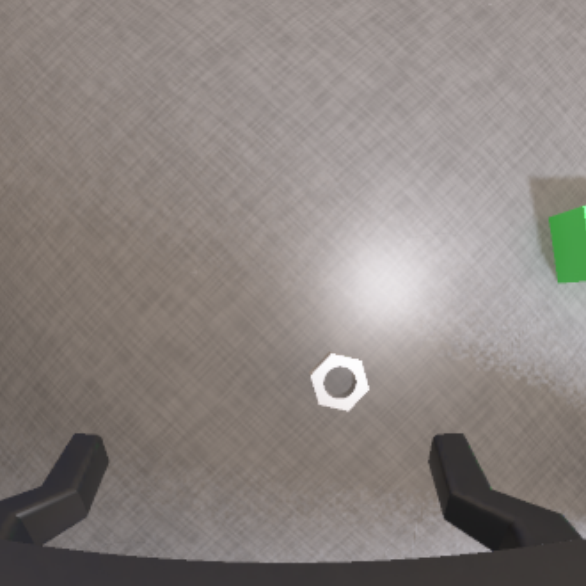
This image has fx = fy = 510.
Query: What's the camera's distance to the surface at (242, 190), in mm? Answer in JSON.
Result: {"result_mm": 391}
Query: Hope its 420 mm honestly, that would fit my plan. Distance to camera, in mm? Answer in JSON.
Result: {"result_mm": 391}
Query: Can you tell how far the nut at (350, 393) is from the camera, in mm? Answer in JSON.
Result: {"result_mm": 371}
